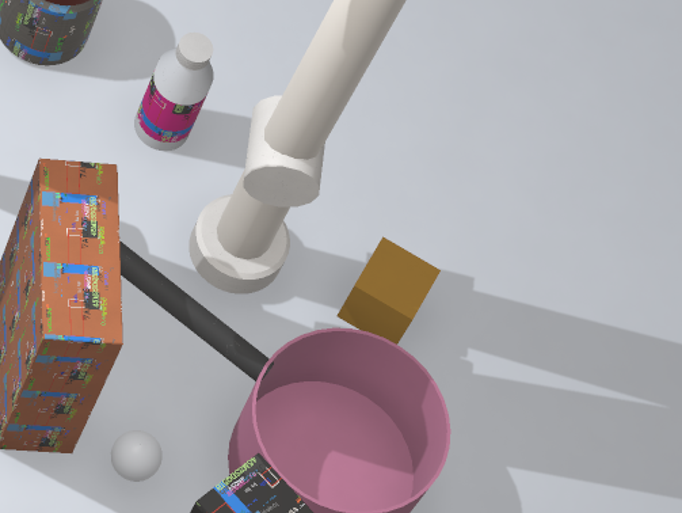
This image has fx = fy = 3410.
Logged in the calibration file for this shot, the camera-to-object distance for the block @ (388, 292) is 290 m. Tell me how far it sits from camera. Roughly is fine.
About 293 cm, going by the photo. Is 290 m a typo?
